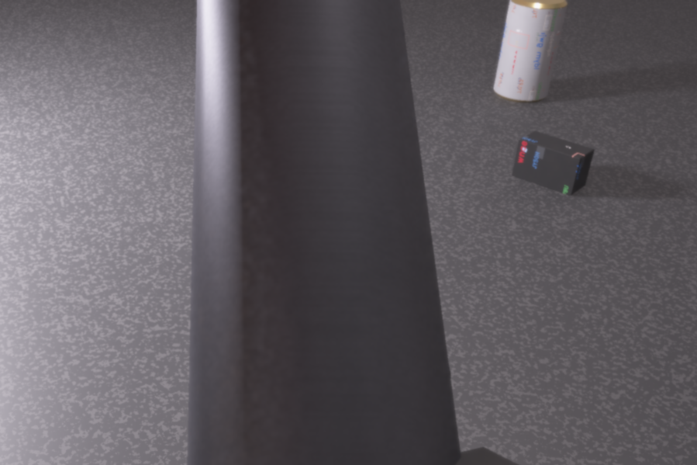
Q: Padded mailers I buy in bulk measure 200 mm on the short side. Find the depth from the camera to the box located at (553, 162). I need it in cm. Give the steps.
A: Actual size ~ 5.0 cm
Edge pixels: (544, 186), (559, 138)
Size in pixels = sqrt((559 - 544)**2 + (186 - 138)**2) = 50 px
Focal length ~ 860 px
Distance = focal length * actual size / size in pixels = 860 * 5.0 / 50 = 86.0 cm
